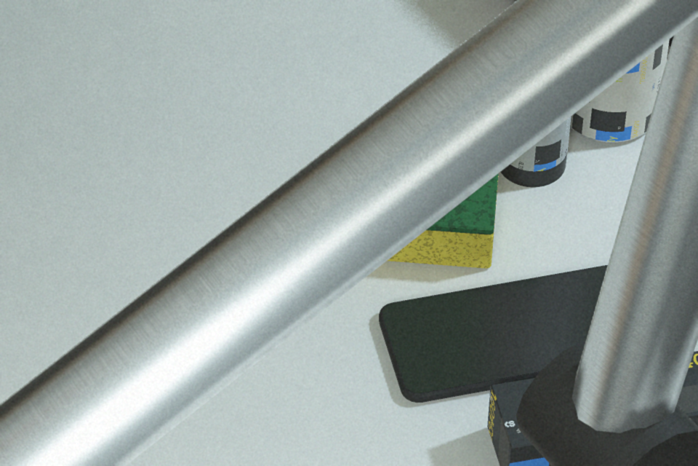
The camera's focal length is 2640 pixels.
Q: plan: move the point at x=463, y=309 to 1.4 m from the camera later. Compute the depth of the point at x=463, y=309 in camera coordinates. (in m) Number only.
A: 1.6
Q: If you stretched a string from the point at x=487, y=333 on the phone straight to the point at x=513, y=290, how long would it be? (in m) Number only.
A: 0.038
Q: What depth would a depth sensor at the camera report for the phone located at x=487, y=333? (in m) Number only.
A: 1.588
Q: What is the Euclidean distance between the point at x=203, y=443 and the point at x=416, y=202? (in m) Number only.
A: 0.489
